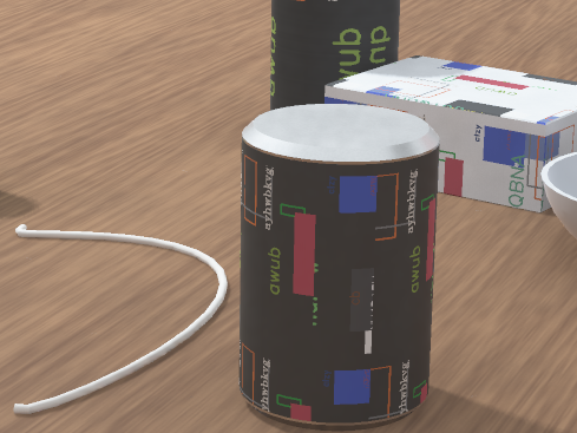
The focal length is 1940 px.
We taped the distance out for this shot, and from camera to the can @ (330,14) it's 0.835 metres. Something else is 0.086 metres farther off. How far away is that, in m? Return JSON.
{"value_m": 0.921}

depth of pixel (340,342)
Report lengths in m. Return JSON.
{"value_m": 0.546}

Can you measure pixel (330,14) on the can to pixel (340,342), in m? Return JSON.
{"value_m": 0.313}

